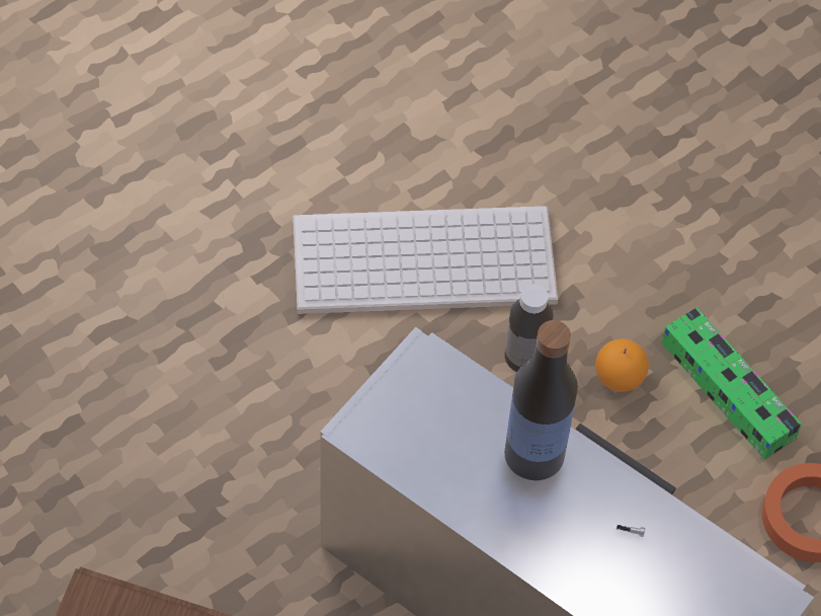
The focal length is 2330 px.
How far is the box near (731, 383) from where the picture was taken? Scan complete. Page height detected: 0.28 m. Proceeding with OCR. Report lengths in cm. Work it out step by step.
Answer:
True size ≈ 18.9 cm
Edge pixels: (675, 320), (786, 445)
Size in the image = √((786 − 675)² + (445 − 320)²) = 167 px
Distance from the camera = focal length × true size / size in the image = 2330 × 18.9 / 167 = 263.7 cm
